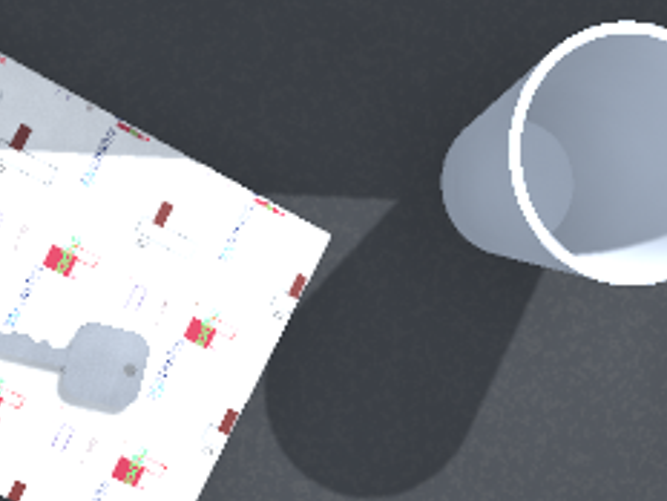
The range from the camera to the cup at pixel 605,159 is 36.1cm.
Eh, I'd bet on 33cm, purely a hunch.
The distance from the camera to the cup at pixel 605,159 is 36.1cm.
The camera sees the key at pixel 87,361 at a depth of 32.7cm.
